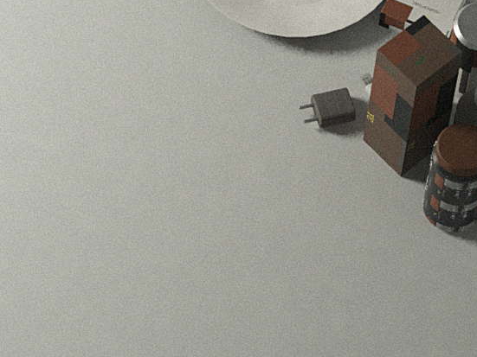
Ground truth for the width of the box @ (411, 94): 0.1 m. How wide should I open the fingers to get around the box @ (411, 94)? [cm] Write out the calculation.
Physical span ≈ 10.0 cm (from the question)
Answer: 10.0 cm
